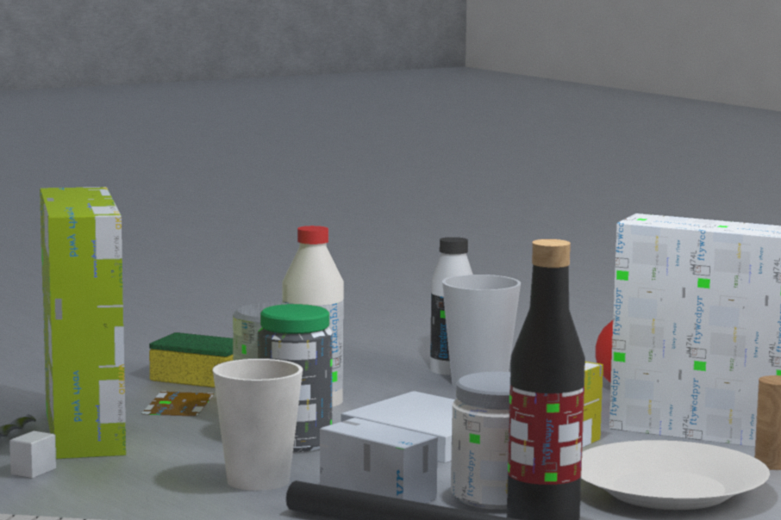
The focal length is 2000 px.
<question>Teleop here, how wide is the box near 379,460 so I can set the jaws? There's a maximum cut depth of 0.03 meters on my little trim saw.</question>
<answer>0.06 meters</answer>
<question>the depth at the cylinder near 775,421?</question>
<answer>1.79 meters</answer>
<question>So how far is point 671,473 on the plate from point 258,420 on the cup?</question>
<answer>0.37 meters</answer>
